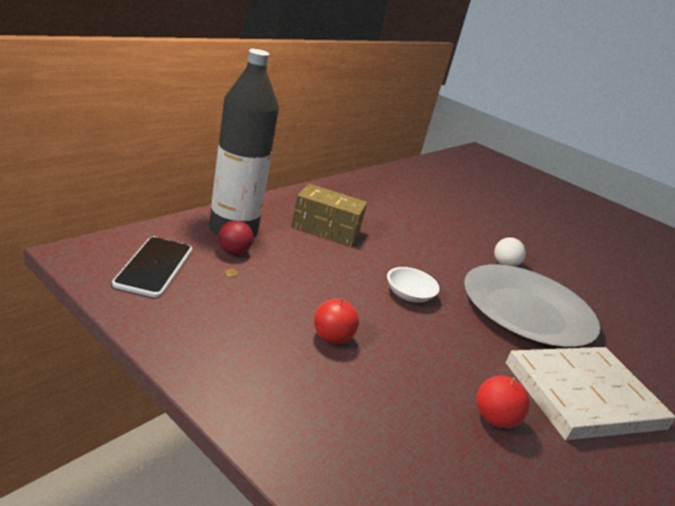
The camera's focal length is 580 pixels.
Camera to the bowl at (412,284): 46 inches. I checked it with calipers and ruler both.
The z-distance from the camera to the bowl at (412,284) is 46 inches.
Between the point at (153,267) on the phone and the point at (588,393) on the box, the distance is 30 inches.
